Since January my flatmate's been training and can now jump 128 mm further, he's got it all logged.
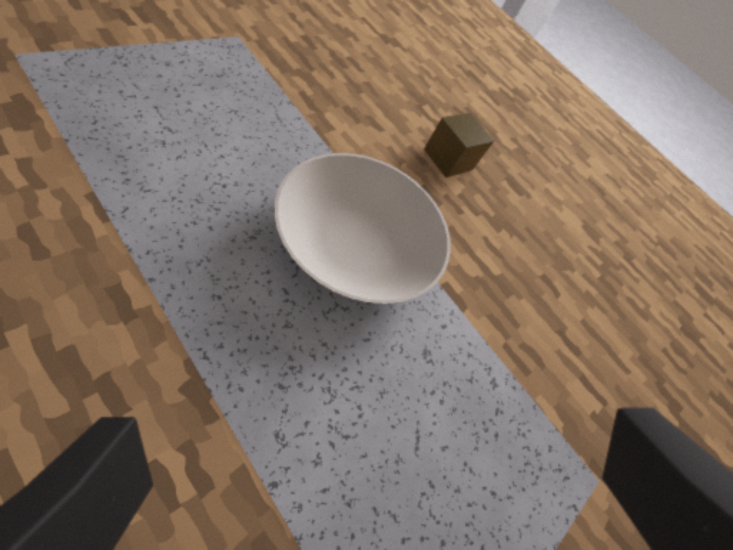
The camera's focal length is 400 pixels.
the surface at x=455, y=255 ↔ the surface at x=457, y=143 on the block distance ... 137 mm
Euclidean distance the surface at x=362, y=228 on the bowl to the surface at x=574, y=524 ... 319 mm
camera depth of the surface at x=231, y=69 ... 473 mm
